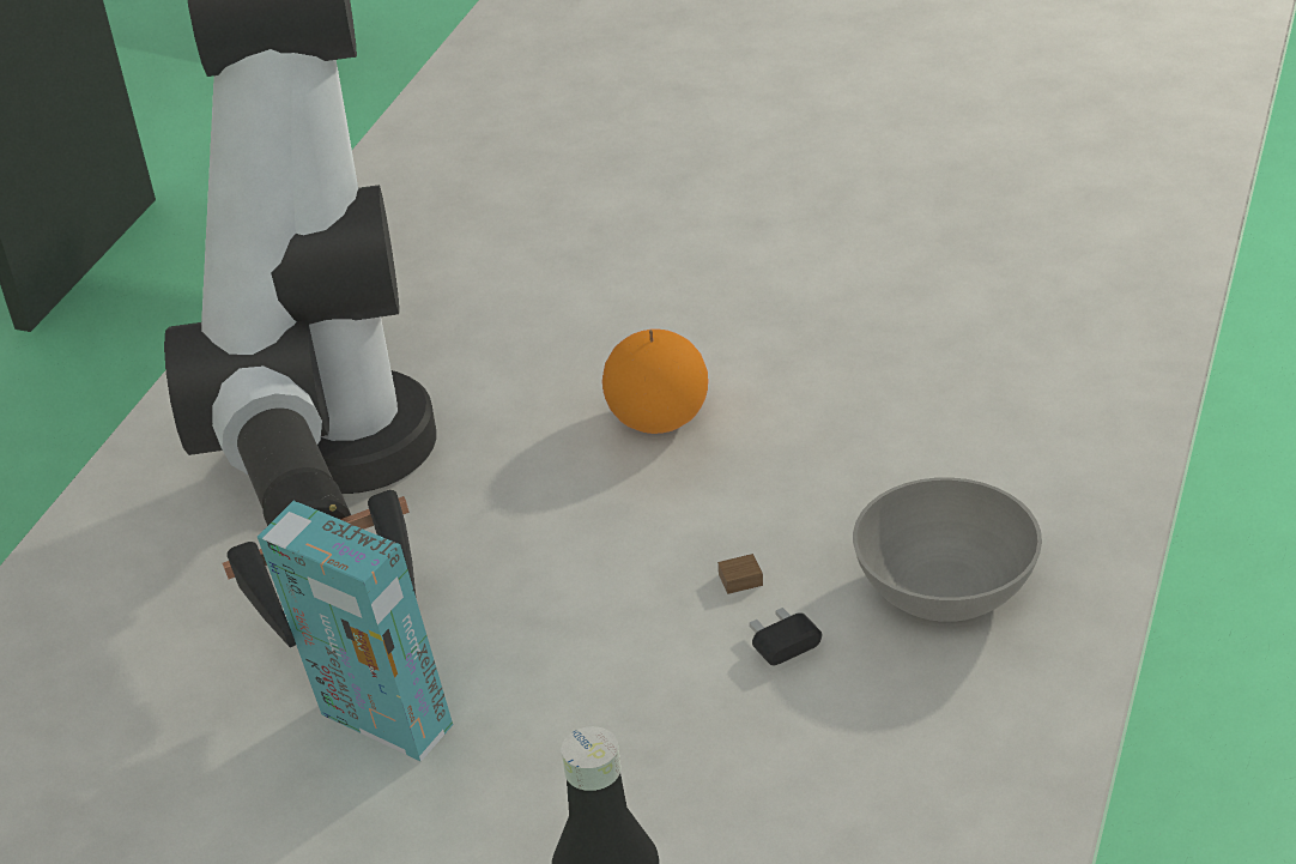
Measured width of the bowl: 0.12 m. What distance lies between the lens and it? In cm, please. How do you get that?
Actual size ≈ 12.0 cm (as stated)
Opposite edges: (855, 550), (1040, 550)
Apparent size = 1040 − 855 = 185 px
Focal length ≈ 2060 px
Distance from the camera = focal length × actual size / apparent size = 2060 × 12.0 / 185 = 133.6 cm
